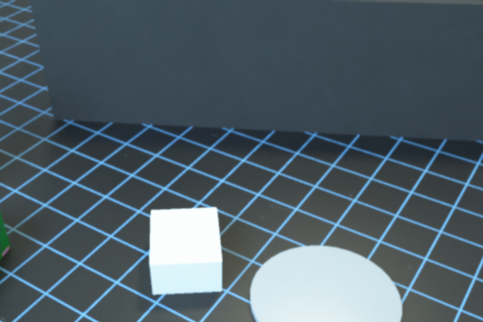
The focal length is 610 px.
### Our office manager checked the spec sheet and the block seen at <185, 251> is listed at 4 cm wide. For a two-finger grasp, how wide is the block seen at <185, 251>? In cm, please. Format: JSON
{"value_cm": 4}

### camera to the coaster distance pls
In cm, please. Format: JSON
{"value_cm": 34.9}

